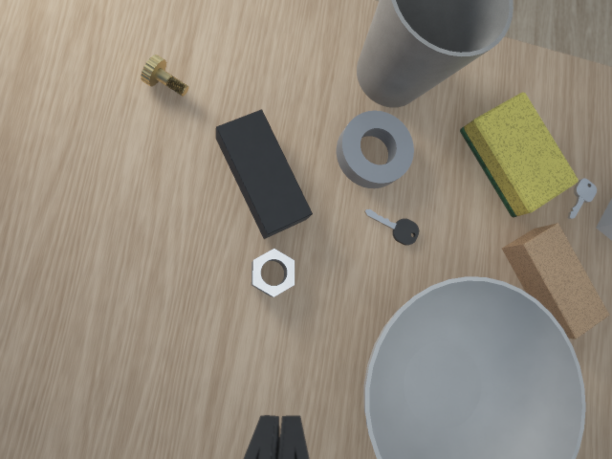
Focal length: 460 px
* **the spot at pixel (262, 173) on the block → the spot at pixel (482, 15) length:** 20.2 centimeters
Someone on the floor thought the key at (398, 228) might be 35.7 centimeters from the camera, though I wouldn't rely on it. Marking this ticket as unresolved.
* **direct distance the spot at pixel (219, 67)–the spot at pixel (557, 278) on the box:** 33.4 centimeters
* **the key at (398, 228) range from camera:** 39 centimeters
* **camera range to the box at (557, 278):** 38.1 centimeters
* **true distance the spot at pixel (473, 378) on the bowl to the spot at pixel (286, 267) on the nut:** 18.5 centimeters
